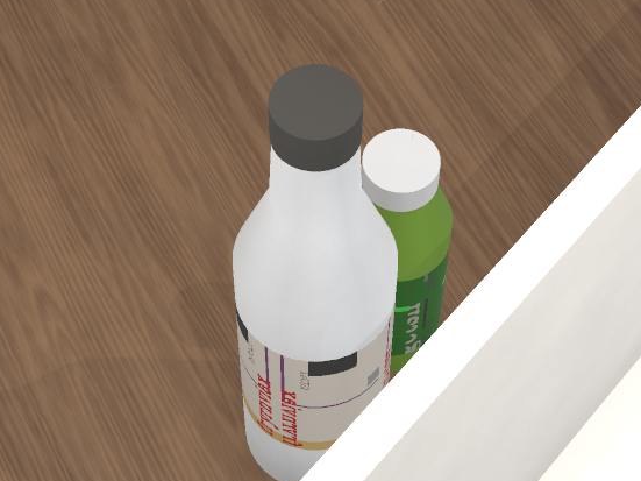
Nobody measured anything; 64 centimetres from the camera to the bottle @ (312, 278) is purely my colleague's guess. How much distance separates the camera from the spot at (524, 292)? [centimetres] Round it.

49 centimetres

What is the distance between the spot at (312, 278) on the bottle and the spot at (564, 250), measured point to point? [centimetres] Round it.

10 centimetres

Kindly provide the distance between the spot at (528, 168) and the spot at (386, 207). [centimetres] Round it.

17 centimetres

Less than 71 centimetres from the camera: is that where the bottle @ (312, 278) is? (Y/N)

Y

